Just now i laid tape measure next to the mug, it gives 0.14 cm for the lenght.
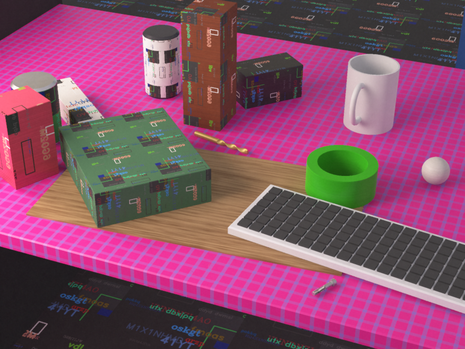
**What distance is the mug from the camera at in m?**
1.42 metres

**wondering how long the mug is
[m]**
That 0.14 cm doesn't fit this picture. I'd estimate 0.14 metres.

